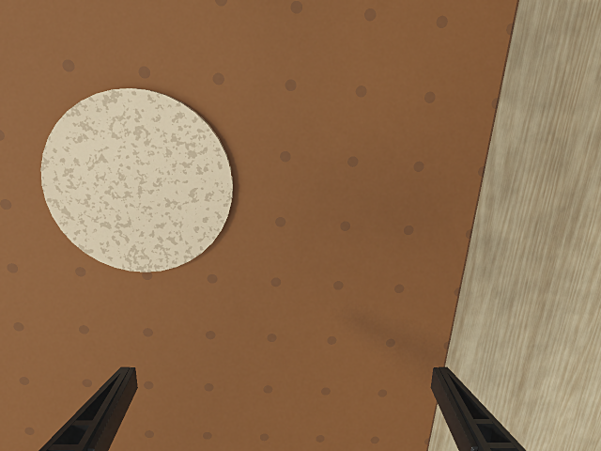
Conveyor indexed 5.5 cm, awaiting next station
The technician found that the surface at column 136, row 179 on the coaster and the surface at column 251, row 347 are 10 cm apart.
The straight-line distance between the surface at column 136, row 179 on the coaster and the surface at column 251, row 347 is 10 cm.
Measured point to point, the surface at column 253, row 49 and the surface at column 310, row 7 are 2.9 cm apart.
